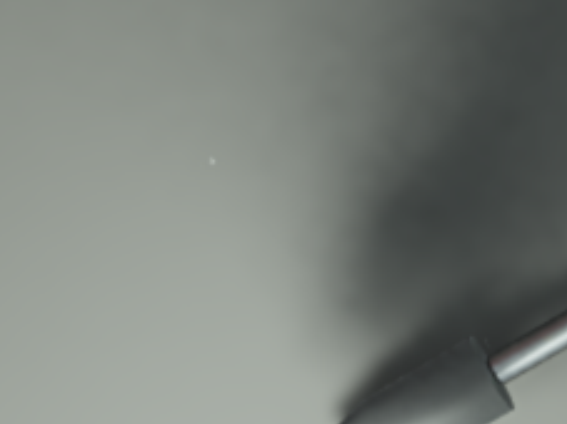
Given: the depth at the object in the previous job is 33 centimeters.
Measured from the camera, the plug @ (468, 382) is 11 centimeters away.
